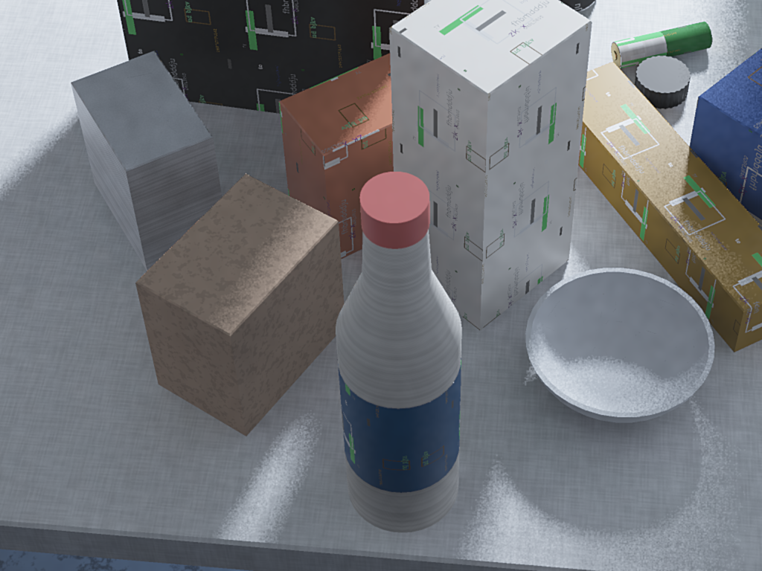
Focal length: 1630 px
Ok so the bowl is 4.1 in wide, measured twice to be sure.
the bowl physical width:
4.1 in.
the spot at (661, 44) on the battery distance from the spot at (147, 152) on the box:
14.4 in.
